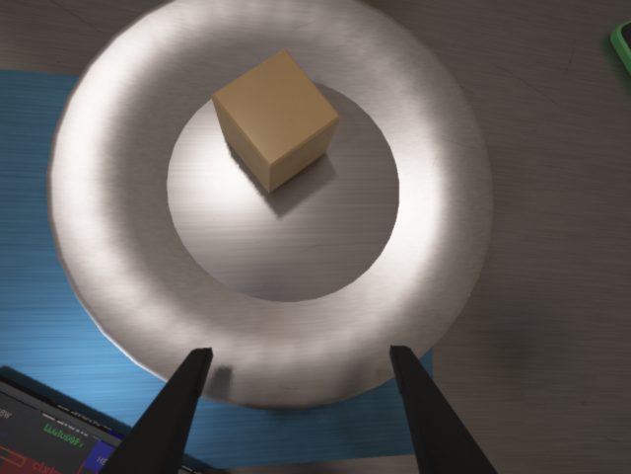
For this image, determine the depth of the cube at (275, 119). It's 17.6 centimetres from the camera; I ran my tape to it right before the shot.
You said it's 17.6 centimetres.
